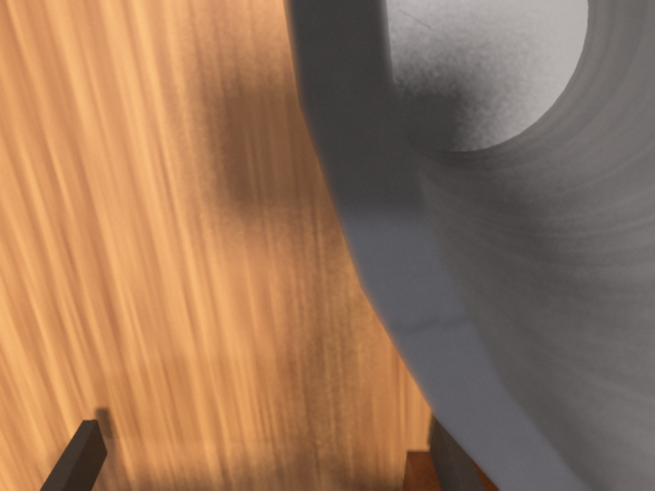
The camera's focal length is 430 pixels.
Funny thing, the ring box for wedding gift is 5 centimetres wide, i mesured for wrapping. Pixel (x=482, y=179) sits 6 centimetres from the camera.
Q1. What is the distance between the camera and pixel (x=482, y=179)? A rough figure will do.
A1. 6 centimetres

